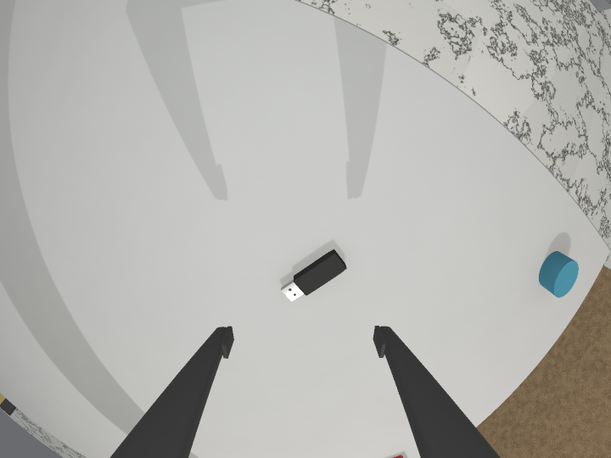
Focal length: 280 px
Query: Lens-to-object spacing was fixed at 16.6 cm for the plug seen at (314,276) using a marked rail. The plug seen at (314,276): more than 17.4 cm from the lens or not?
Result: no
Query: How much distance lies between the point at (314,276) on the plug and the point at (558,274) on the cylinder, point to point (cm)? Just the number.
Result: 19.2
